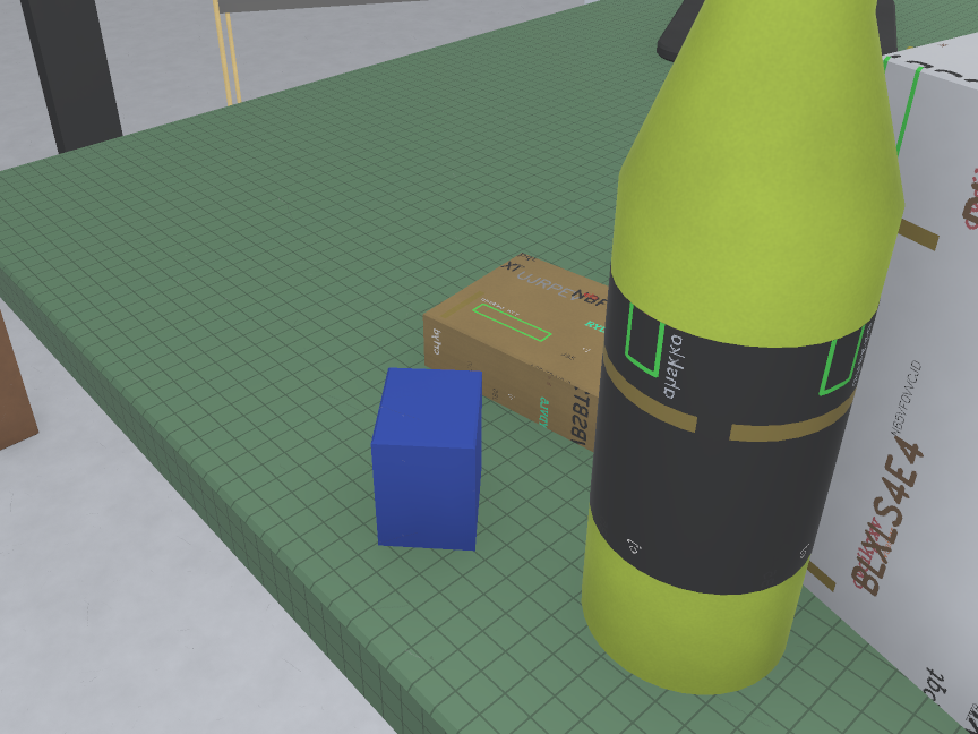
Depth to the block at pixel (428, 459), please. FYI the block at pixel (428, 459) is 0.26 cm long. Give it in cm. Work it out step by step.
0.26 cm can't be right, so I'll go by the picture.
Actual size ~ 5.7 cm
Opposite edges: (423, 547), (429, 369)
Apparent size = sqrt((429 - 423)**2 + (547 - 369)**2) = 178 px
Focal length ~ 940 px
Distance = focal length * actual size / apparent size = 940 * 5.7 / 178 = 30.1 cm
